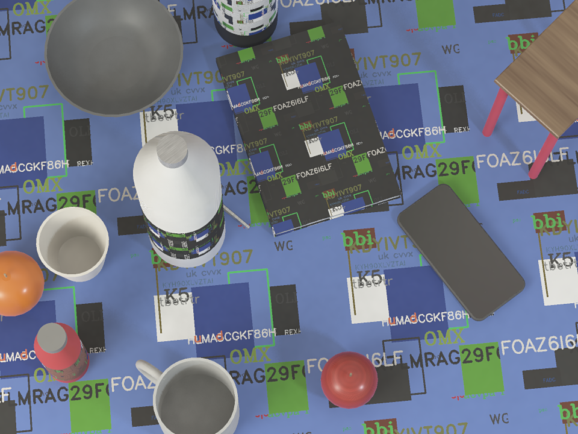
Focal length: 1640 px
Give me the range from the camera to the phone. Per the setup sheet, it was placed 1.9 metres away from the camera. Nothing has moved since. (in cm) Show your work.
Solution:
Depth = 190.0 cm, as given
There's nothing to calculate: the depth is 190.0 cm.
